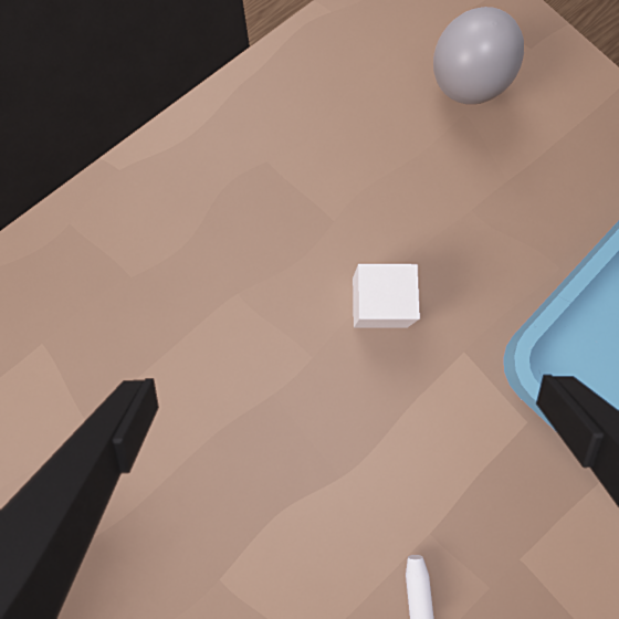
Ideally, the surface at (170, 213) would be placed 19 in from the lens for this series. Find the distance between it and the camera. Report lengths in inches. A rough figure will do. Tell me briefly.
I'd say 9 in.
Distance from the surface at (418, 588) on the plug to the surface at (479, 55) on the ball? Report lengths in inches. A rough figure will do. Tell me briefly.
Close to 9 in.
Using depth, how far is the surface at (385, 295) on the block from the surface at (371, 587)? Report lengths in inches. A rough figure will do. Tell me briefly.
Around 5 in, point to point.
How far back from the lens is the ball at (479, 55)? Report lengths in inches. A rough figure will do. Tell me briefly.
I'd estimate 8 in.
